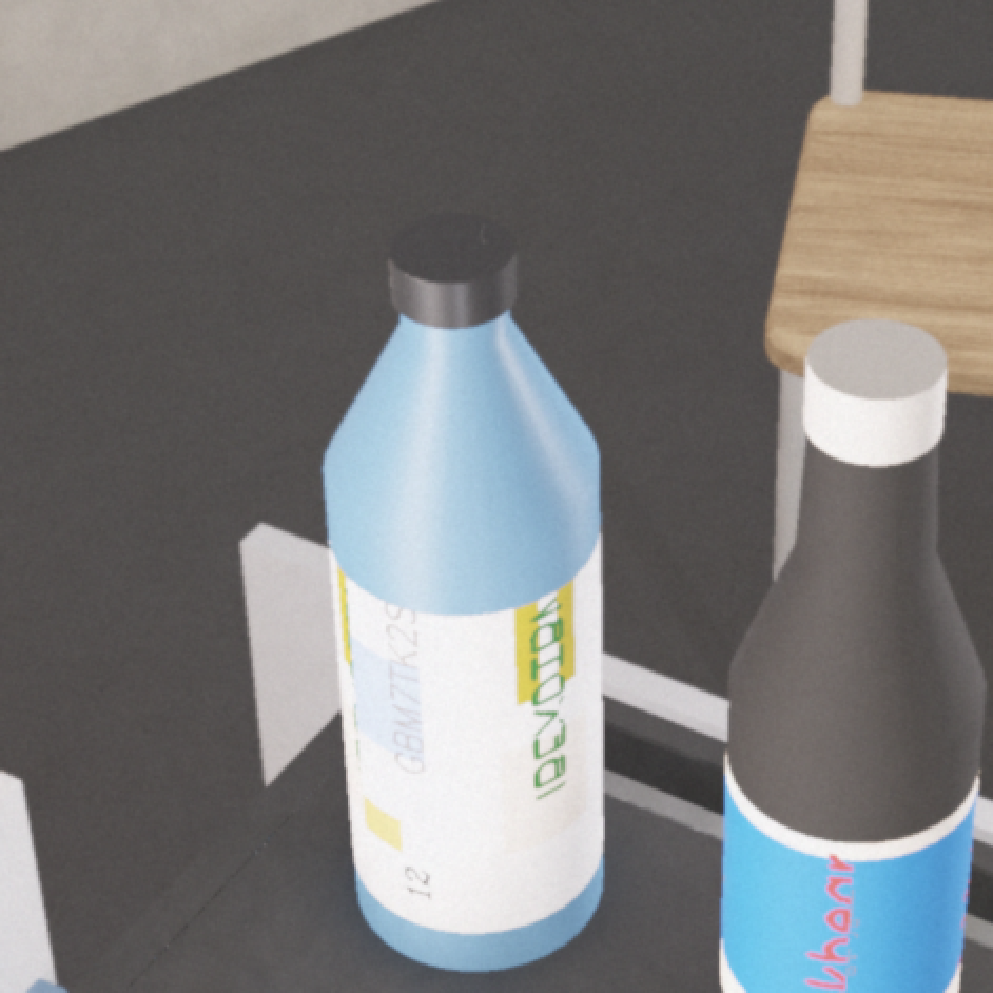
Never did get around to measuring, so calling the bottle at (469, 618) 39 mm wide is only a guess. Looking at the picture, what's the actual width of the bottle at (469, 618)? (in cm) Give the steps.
Depth: about 76.8 cm
Edge pixels: (335, 596), (600, 588)
Apparent size = sqrt((600 - 335)^2 + (596 - 588)^2) = 265 px
Focal length: about 3050 px
True size = depth * apparent size / focal length = 76.8 * 265 / 3050 = 6.7 cm
